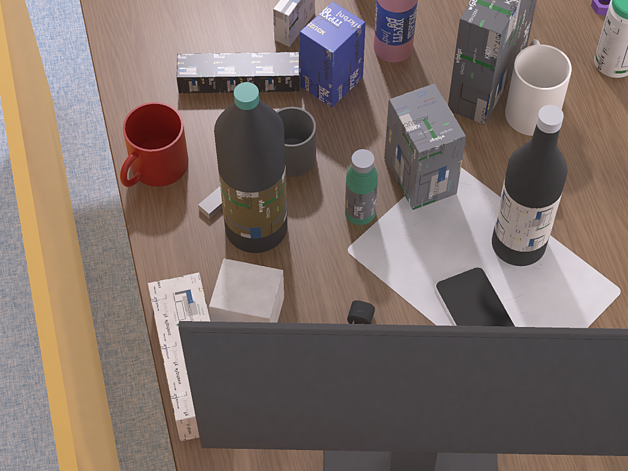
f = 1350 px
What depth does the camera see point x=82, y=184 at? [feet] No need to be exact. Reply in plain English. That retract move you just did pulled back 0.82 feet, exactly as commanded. Relative to the camera, point x=82, y=184 sits at a depth of 9 feet.
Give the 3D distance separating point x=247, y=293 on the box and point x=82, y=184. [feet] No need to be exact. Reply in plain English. The Euclidean distance from point x=247, y=293 on the box to point x=82, y=184 measures 3 feet.
